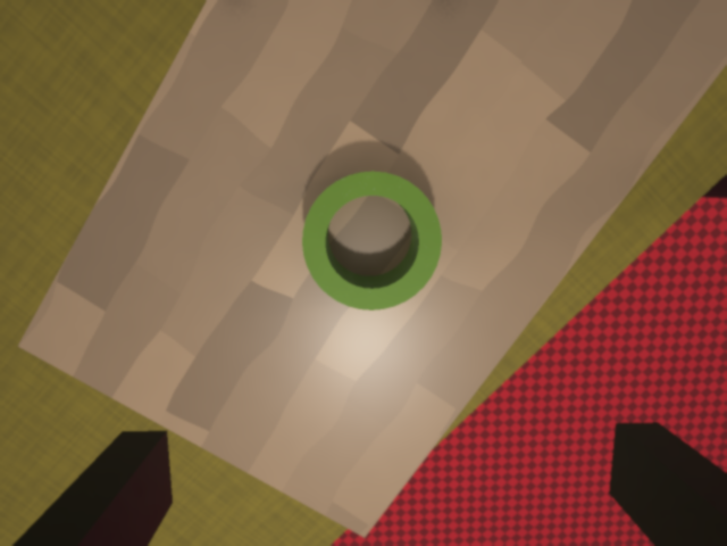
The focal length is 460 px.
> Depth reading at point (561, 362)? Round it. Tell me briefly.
1.35 meters, roughly.
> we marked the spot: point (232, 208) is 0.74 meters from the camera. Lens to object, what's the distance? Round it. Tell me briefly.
0.74 meters.
